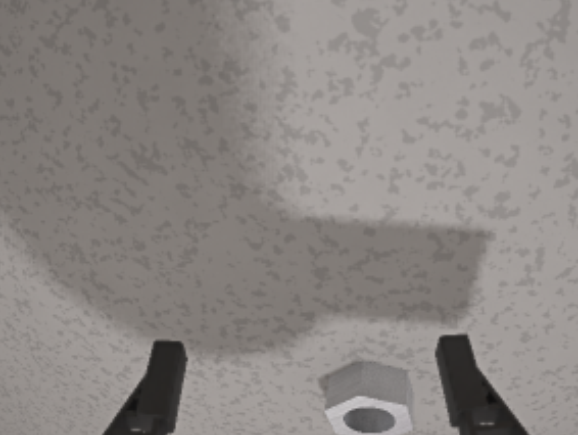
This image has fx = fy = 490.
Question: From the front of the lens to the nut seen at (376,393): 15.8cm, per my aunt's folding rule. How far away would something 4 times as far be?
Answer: 63.2cm.

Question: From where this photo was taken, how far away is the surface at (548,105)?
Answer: 10.4cm.

